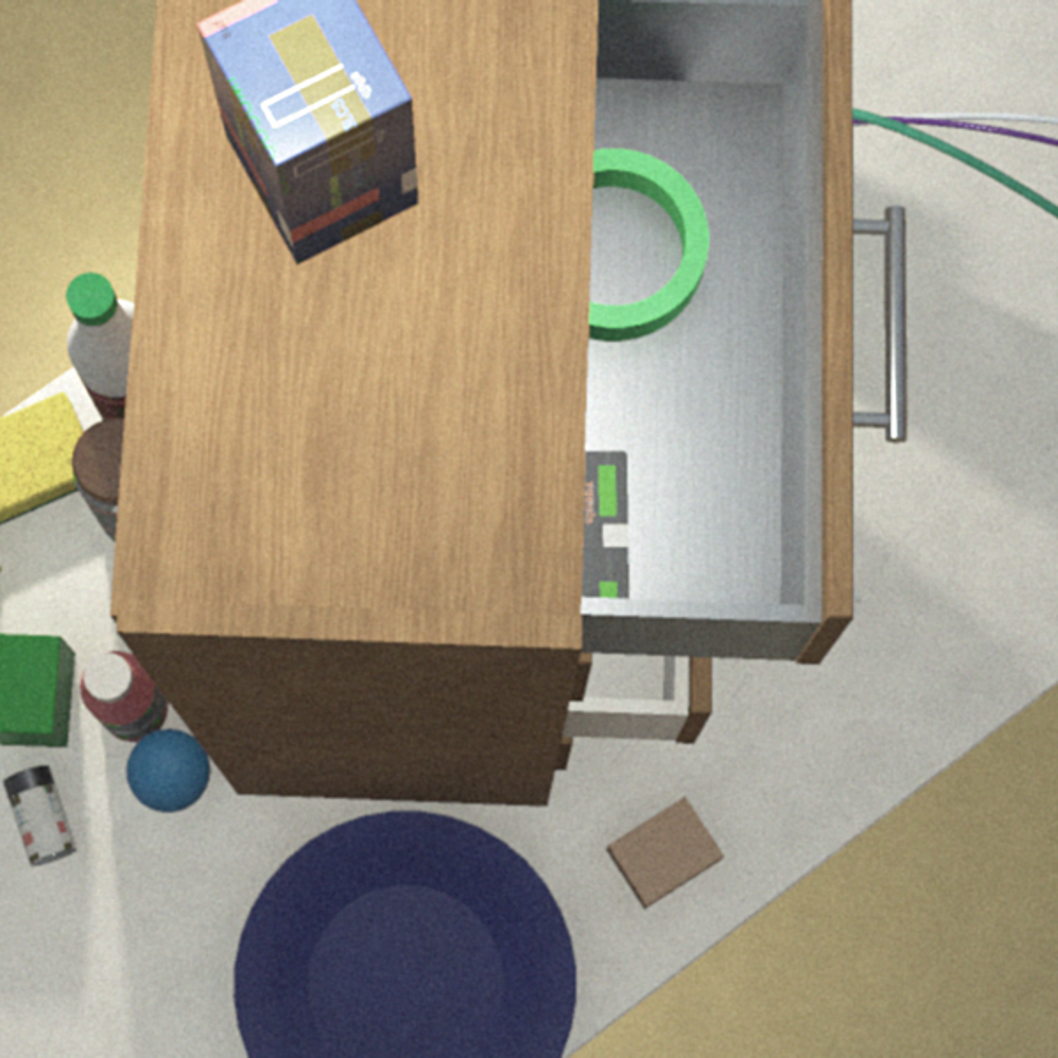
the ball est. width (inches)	2.2
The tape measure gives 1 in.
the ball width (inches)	1
